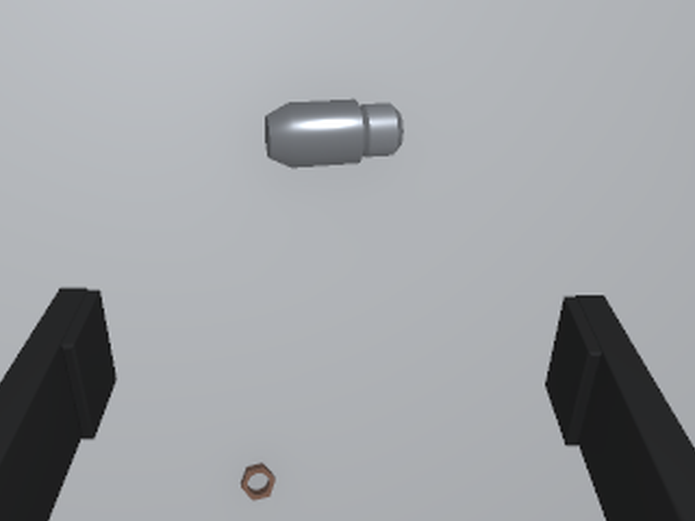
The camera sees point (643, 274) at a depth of 0.27m.
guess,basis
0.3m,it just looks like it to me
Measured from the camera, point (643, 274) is 0.27m away.
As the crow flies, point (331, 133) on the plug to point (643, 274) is 0.13m.
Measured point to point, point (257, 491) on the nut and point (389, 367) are 0.06m apart.
